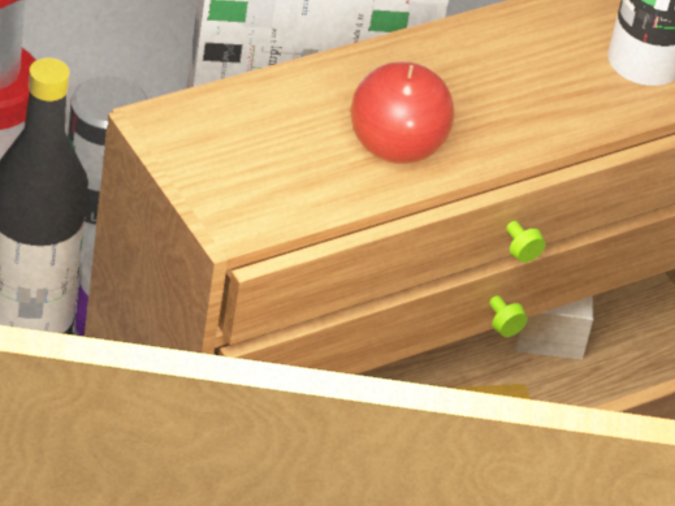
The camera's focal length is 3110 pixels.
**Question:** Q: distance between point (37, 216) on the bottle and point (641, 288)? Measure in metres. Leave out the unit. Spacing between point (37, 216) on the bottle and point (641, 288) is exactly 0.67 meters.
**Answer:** 0.67

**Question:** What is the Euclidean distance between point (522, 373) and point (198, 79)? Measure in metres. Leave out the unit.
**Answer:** 0.48

